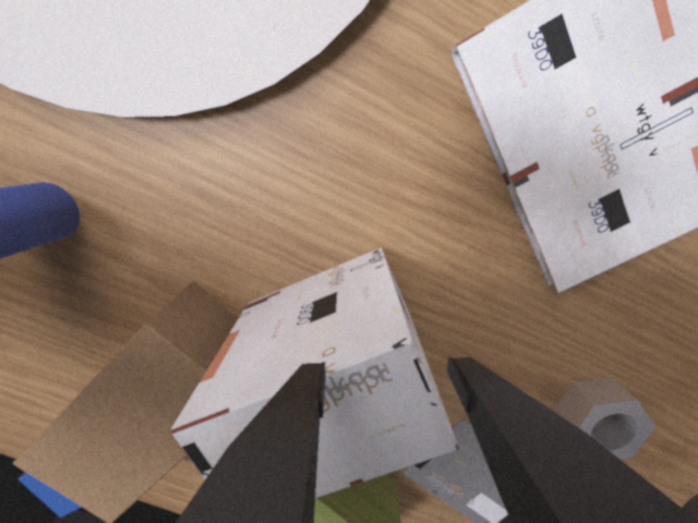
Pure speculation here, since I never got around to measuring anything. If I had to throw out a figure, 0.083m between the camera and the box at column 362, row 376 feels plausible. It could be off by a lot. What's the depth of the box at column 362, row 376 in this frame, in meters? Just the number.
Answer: 0.104
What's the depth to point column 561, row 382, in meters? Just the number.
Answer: 0.215
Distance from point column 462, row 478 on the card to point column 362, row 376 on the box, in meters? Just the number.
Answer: 0.182
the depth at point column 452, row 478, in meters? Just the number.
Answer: 0.236
